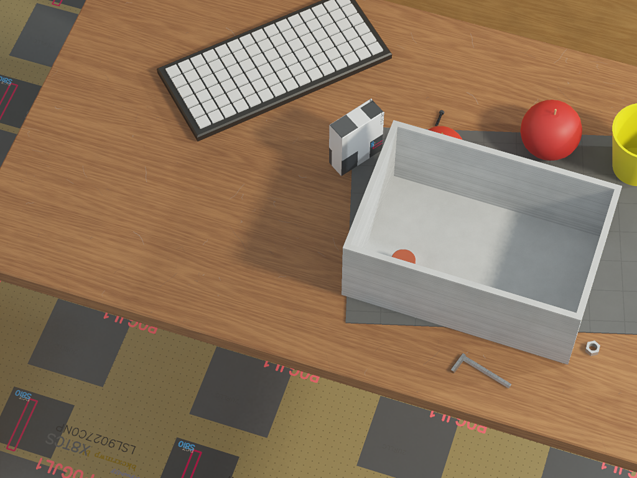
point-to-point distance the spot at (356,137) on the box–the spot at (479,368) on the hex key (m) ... 0.3
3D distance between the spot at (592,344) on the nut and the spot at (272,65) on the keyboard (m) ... 0.6
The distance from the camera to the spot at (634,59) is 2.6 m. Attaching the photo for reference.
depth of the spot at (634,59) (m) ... 2.6
